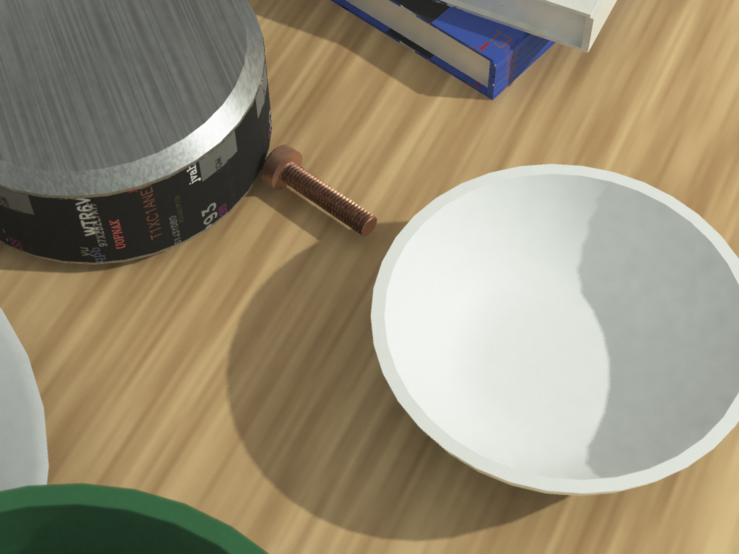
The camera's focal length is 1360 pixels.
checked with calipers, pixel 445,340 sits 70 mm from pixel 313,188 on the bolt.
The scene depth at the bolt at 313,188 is 438 mm.
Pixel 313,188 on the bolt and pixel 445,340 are 70 mm apart.
